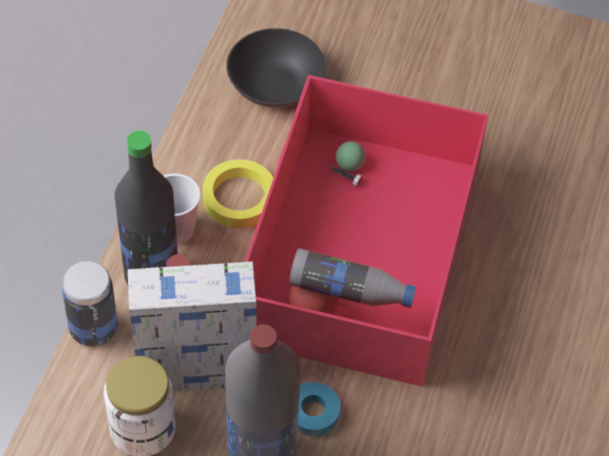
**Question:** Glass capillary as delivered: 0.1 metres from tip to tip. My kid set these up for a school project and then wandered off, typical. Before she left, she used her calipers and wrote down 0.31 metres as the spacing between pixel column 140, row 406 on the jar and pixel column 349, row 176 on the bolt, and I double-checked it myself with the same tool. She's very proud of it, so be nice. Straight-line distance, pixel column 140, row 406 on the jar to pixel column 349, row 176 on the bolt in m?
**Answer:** 0.31 metres

